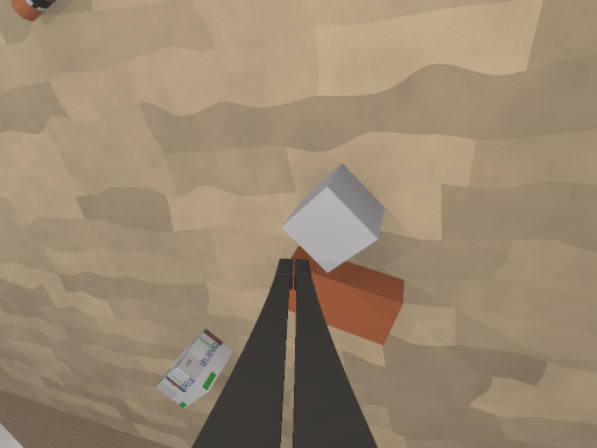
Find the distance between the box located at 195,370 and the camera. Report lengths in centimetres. 30.3cm.
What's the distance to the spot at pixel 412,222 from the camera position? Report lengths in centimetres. 20.6cm.
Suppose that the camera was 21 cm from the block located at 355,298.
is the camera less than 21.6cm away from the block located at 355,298 Yes.
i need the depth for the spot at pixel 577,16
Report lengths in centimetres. 13.2cm.
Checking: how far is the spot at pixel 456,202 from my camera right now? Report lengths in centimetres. 18.4cm.
